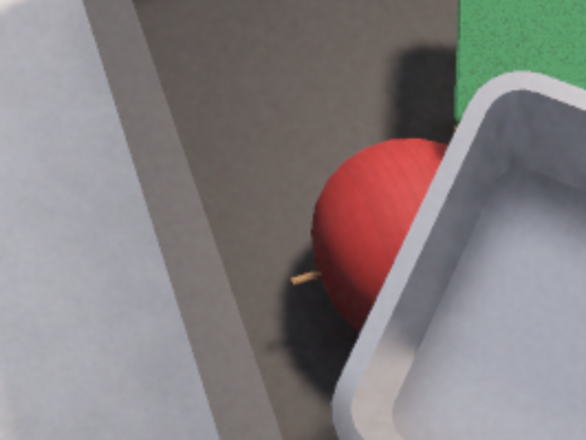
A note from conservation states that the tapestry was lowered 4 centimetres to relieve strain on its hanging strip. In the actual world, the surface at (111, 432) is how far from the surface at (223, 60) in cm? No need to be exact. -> 16 centimetres
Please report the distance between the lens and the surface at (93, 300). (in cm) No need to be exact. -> 38 centimetres
